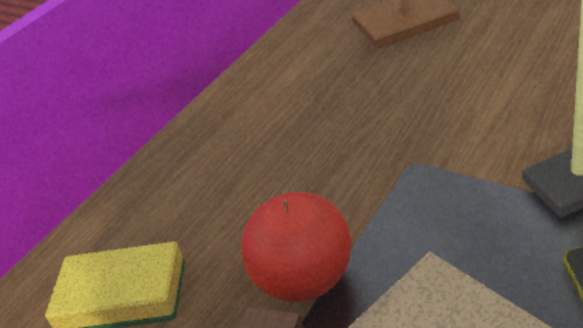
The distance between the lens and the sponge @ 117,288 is 57.3 centimetres.
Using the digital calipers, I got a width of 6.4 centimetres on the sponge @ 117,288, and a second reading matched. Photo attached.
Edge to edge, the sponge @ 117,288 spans 6.4 centimetres.
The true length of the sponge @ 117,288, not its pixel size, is 9.9 centimetres.
